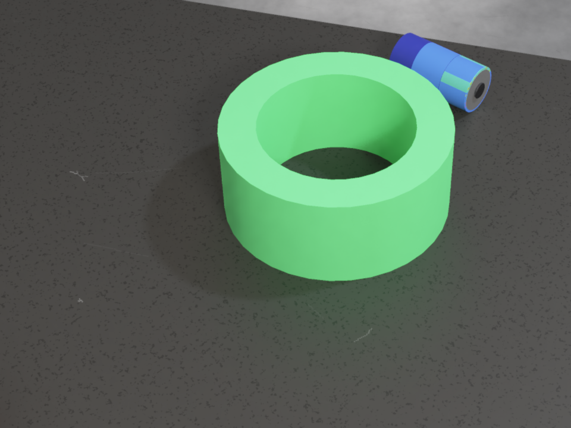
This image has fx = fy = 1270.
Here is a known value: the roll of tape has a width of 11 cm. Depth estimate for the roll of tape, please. 57.7 cm.
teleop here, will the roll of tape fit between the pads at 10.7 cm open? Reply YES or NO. NO.
